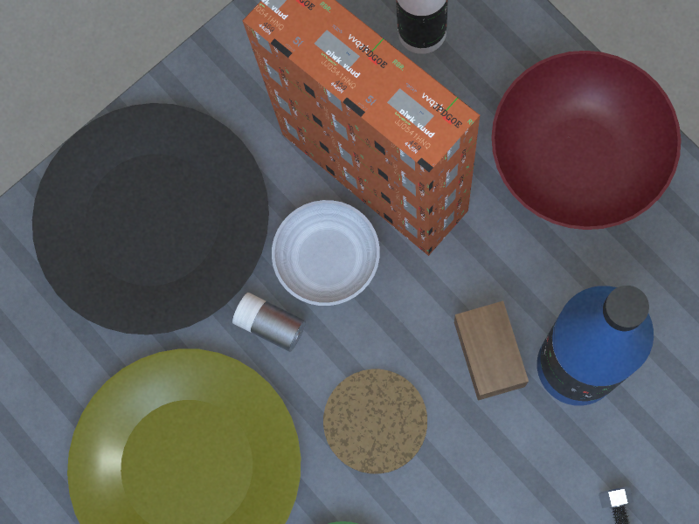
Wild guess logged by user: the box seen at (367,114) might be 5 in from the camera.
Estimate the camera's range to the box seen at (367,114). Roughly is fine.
37 in.

